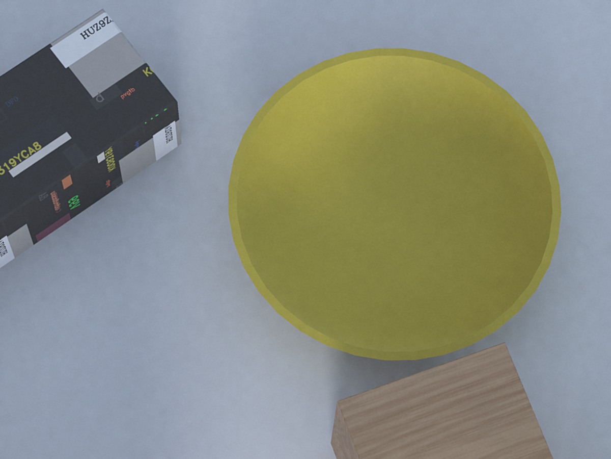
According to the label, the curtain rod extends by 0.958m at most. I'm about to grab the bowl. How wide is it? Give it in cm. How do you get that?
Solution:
Depth: about 65.5 cm
Edges: (228, 204), (560, 204)
Apparent size = 560 - 228 = 332 px
Focal length: about 1910 px
Real size = depth * apparent size / focal length = 65.5 * 332 / 1910 = 11.4 cm
